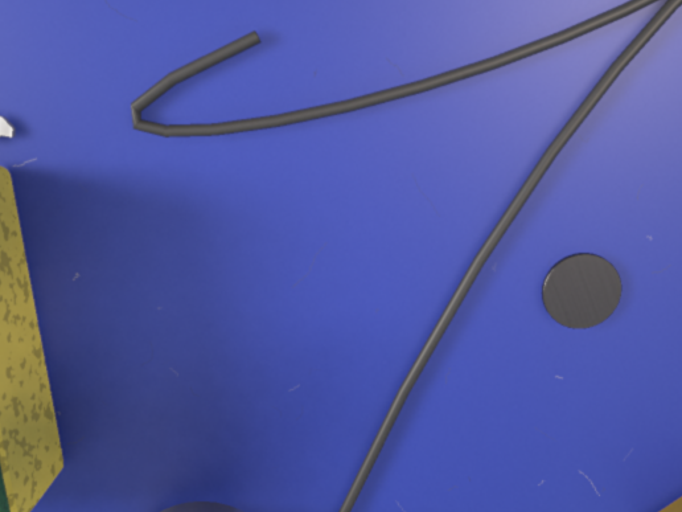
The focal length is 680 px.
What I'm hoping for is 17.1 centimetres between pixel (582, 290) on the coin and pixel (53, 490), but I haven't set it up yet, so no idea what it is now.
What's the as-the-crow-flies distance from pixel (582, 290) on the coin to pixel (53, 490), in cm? 17.9
